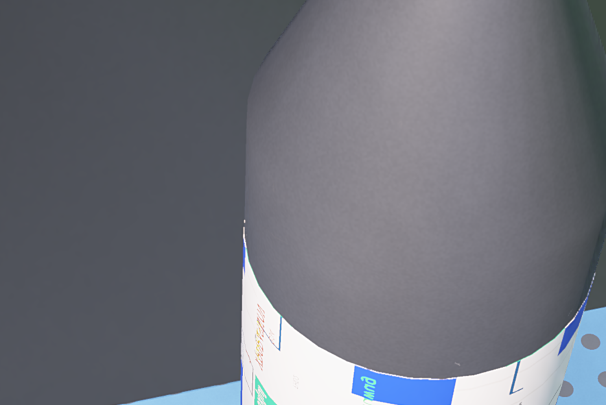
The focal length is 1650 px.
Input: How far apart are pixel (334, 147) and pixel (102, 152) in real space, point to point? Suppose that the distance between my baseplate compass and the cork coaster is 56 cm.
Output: 153.6 cm
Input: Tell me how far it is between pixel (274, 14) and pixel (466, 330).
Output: 166.7 cm
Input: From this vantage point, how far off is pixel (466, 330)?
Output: 32.1 cm
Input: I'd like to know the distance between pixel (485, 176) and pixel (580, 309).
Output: 6.2 cm
